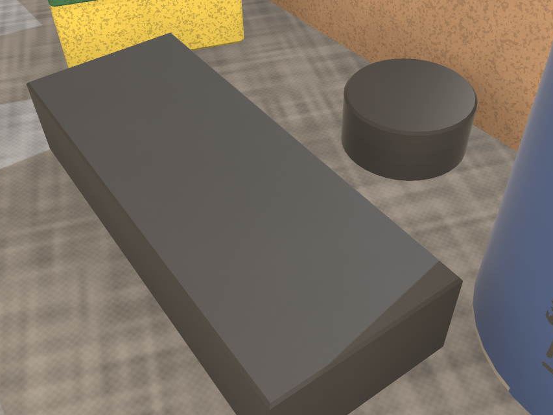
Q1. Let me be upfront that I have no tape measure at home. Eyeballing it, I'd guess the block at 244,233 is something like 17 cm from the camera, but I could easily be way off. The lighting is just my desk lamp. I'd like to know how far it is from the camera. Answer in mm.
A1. 173 mm

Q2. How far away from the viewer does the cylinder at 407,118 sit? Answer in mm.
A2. 224 mm

